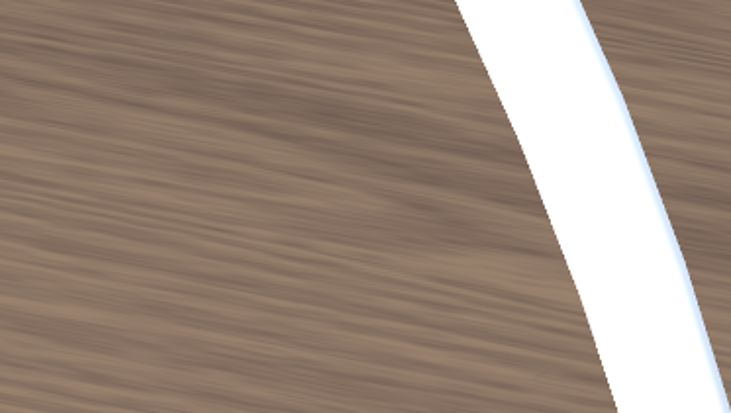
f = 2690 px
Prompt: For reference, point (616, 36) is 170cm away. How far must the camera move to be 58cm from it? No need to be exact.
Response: 112cm

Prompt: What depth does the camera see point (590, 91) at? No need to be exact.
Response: About 23cm

